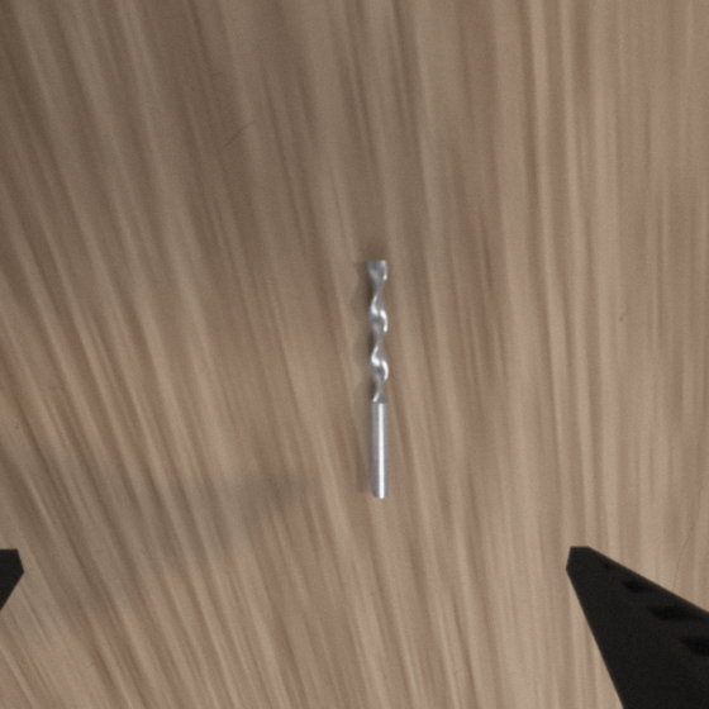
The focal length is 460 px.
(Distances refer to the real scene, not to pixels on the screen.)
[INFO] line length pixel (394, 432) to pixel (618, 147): 99 mm
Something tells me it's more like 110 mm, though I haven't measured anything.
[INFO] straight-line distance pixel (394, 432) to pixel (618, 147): 99 mm
